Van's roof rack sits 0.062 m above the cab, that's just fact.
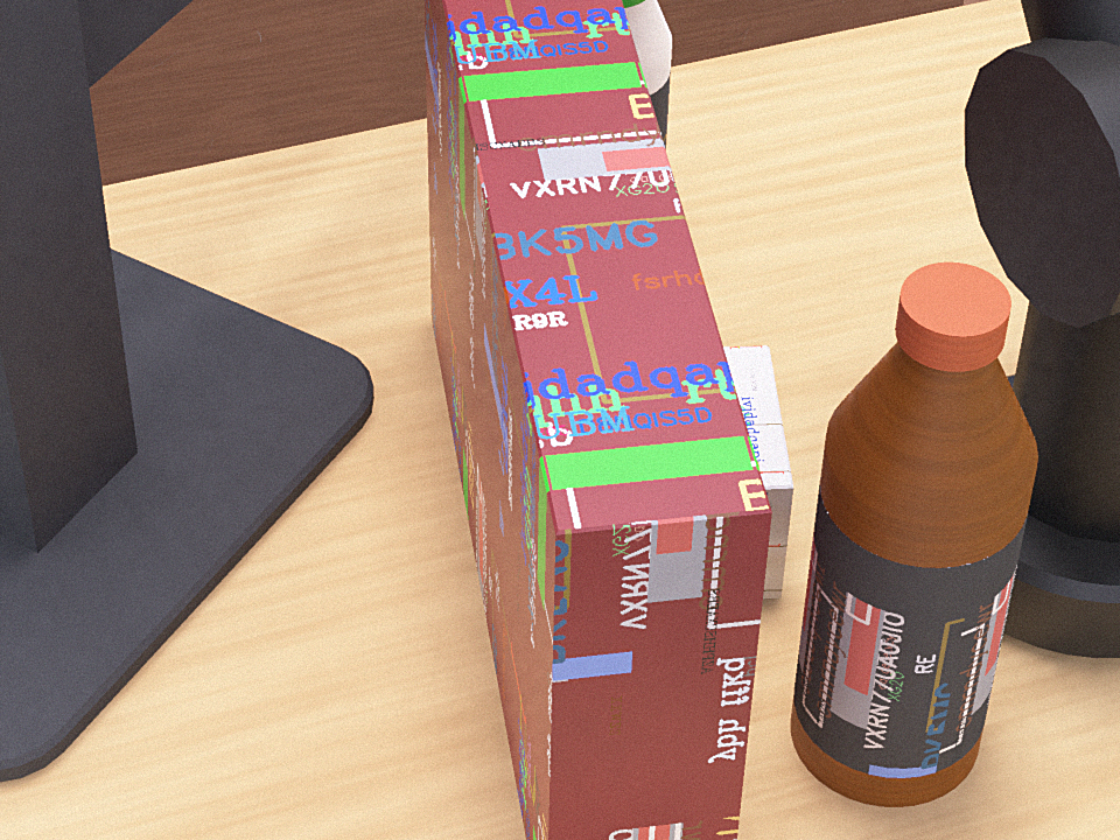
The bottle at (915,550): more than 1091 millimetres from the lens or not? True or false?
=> false
